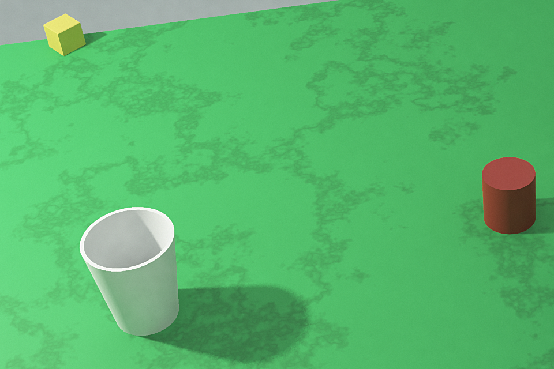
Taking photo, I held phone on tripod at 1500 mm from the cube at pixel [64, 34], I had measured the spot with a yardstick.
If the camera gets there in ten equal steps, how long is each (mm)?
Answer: 150 mm
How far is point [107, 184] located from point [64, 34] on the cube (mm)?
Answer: around 265 mm
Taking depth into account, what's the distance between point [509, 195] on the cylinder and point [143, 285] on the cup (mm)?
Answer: around 330 mm
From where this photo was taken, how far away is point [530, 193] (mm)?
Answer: around 1154 mm
